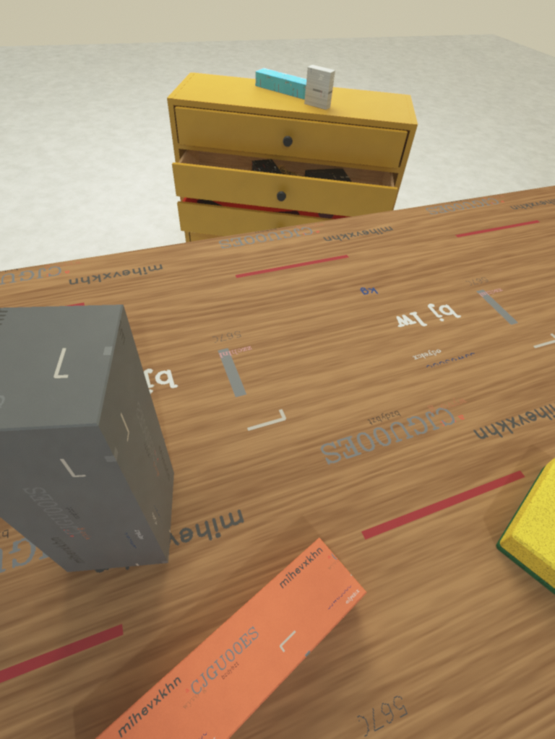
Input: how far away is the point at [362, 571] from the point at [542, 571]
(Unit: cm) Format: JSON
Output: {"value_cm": 13.1}
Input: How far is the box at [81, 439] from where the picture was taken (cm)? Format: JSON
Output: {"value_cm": 17.1}
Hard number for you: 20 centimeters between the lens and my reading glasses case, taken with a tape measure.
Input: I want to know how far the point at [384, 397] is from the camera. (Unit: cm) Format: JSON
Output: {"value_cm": 42.2}
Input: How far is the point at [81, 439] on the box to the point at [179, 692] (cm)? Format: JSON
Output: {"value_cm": 16.7}
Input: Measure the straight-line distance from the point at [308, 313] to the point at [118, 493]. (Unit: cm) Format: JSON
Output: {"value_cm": 33.6}
